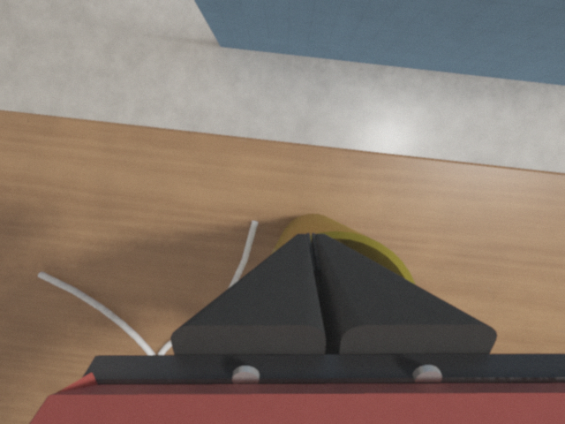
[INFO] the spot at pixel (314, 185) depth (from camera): 233 mm
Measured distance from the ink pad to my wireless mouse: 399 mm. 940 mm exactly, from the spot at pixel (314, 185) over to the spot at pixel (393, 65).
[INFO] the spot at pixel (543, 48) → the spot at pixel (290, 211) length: 912 mm
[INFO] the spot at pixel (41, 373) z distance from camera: 252 mm
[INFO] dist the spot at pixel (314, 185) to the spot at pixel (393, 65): 940 mm
